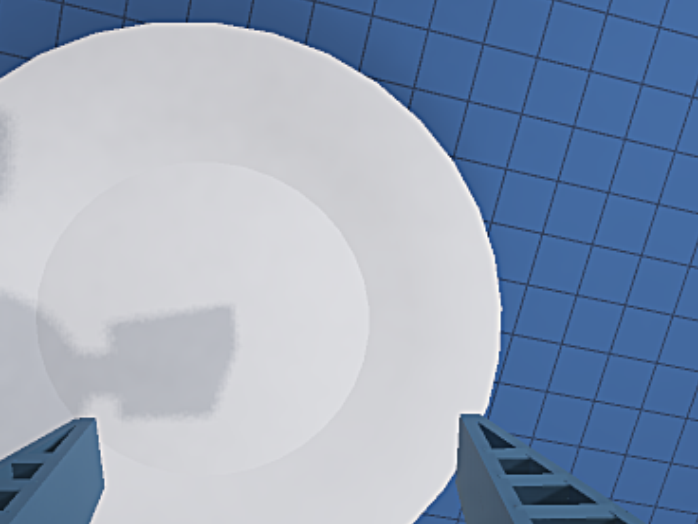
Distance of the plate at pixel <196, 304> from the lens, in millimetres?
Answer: 240 millimetres
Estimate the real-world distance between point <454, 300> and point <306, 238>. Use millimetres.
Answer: 64 millimetres
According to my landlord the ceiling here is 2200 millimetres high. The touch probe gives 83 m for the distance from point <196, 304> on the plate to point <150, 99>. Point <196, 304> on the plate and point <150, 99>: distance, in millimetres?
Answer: 83 m can't be right. It looks like about 83 millimetres.
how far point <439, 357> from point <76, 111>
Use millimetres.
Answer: 169 millimetres
